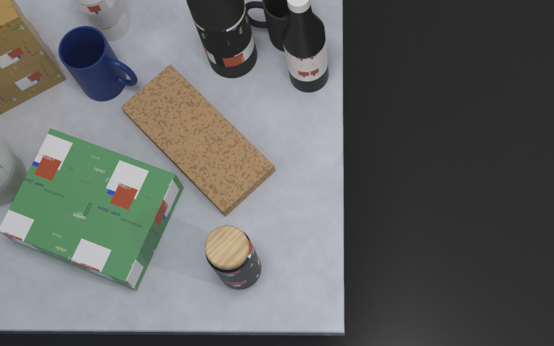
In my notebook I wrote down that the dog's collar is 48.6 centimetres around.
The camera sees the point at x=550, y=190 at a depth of 190.1 centimetres.
